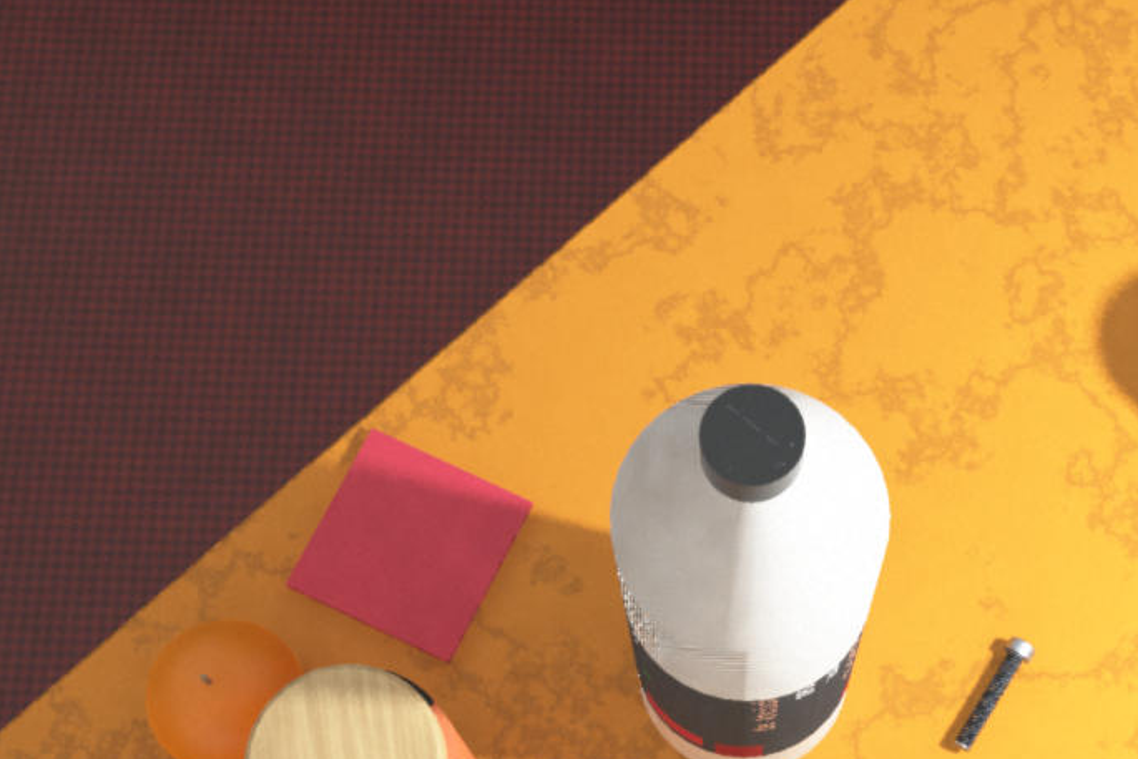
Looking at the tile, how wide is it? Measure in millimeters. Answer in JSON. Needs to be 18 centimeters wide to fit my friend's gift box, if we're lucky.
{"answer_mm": 78}
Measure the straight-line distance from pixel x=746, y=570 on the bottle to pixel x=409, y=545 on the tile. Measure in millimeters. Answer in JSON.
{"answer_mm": 306}
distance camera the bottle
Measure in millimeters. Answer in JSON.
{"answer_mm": 613}
